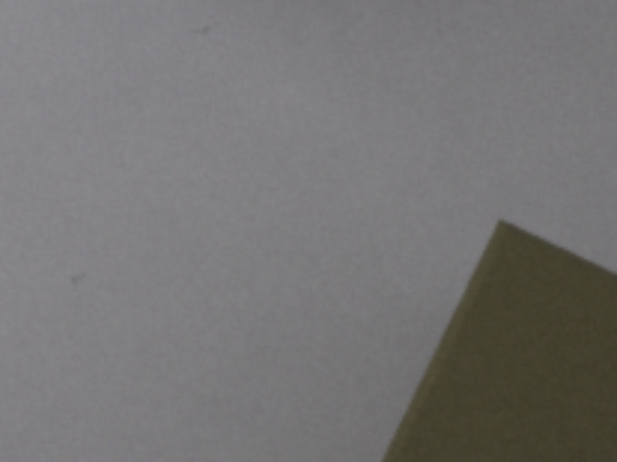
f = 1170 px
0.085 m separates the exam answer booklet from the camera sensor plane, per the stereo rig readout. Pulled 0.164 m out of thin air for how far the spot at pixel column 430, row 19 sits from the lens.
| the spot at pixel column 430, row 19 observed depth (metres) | 0.225 |
